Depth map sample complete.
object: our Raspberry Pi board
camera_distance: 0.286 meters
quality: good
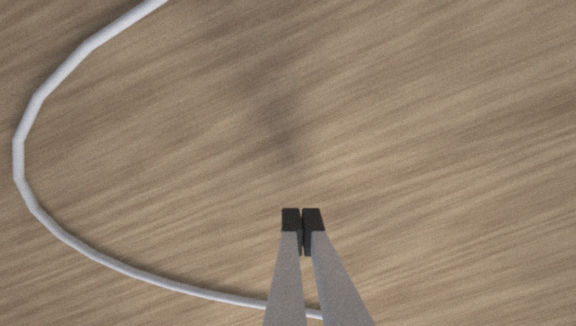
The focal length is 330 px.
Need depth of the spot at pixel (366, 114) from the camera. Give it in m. 0.127
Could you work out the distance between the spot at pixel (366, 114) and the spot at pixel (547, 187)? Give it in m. 0.083
